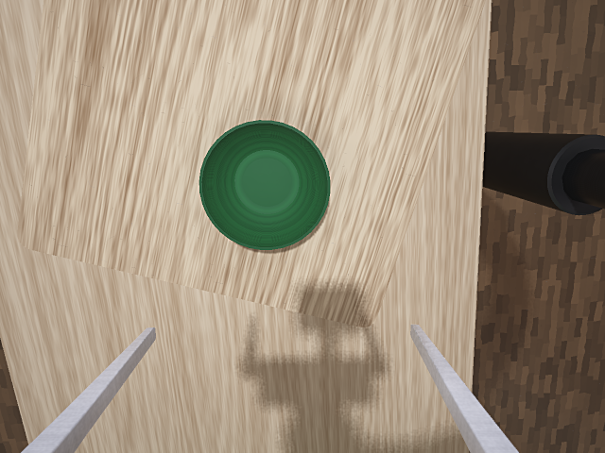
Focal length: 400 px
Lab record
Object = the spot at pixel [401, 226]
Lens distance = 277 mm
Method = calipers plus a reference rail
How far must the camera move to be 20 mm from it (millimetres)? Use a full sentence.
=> That comes to 257 mm.
